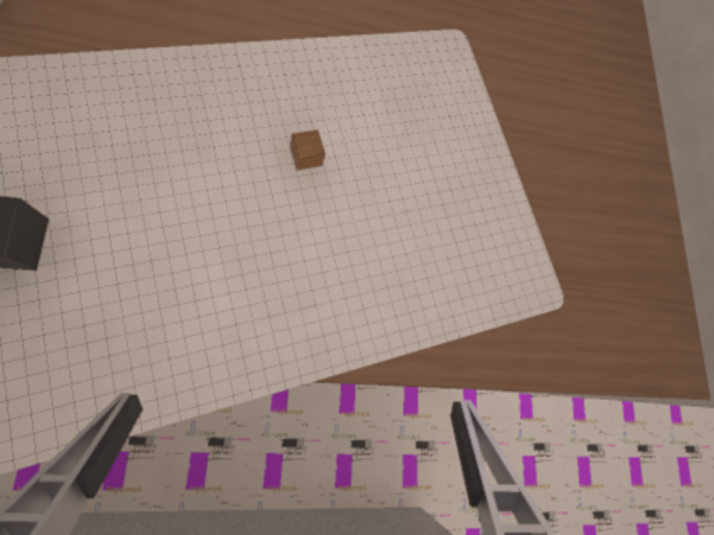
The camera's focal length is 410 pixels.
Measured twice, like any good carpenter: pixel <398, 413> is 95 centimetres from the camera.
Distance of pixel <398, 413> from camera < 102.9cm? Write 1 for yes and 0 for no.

1

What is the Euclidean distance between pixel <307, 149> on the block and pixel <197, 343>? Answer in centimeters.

Straight-line distance, pixel <307, 149> on the block to pixel <197, 343>: 15.1cm.

